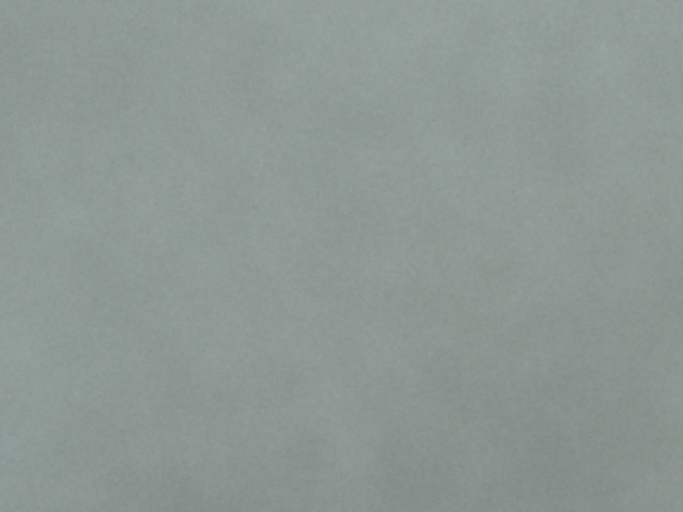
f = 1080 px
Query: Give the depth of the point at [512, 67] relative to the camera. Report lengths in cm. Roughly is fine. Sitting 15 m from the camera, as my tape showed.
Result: Roughly 15 centimetres. The 15 m figure must have the wrong number or unit.
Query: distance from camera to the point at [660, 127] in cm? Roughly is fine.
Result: Approximately 15 centimetres
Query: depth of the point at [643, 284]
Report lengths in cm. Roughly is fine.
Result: Approximately 15 centimetres
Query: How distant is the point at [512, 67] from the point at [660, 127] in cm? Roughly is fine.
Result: Approximately 2 centimetres
